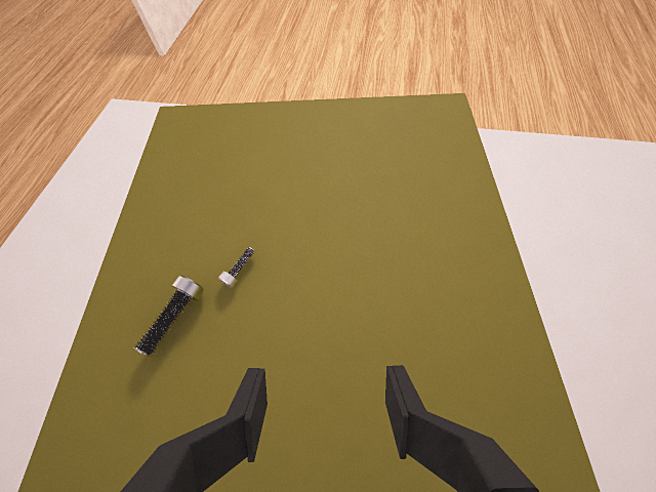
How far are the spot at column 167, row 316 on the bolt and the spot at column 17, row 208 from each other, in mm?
1885
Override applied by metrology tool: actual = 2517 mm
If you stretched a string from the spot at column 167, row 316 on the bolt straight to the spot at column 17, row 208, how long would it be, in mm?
2517
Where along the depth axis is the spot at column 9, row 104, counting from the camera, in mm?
2569
